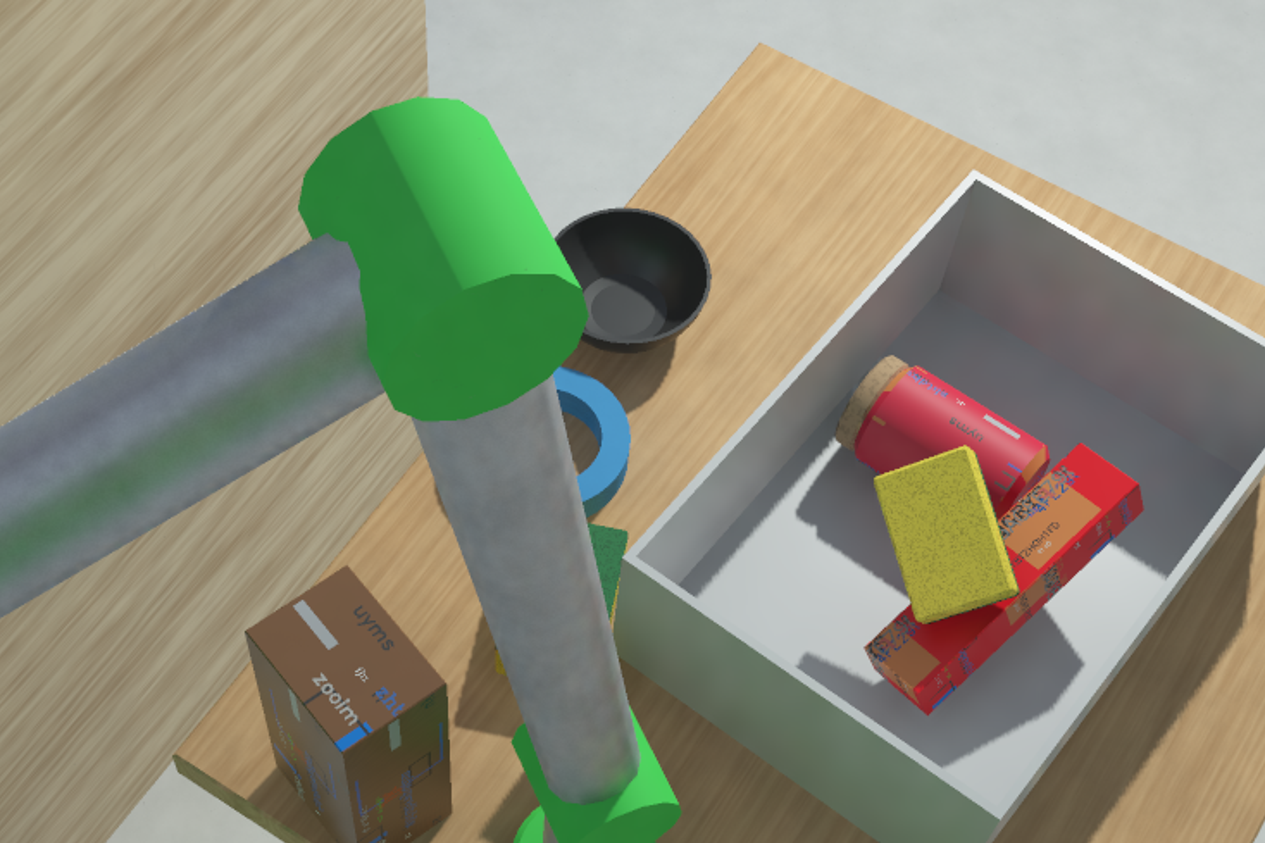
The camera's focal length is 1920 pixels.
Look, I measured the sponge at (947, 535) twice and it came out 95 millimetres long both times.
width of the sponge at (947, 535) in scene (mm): 62
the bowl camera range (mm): 1369
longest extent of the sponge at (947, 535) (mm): 95
